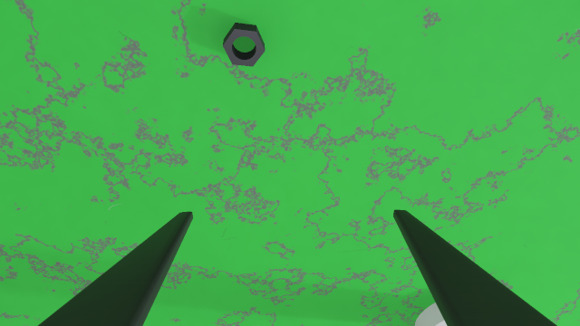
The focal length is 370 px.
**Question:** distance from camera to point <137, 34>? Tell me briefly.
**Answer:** About 165 mm from the camera.

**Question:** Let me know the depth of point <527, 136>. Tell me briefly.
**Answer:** Looks like 220 mm.

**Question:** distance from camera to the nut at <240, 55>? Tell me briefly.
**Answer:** 170 mm or so.

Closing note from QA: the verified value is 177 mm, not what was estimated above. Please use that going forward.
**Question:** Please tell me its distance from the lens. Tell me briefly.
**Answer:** The depth is 177 mm.

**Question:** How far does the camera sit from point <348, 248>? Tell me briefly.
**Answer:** 283 mm from the camera.

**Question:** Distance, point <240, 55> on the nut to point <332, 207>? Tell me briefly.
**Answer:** 123 mm

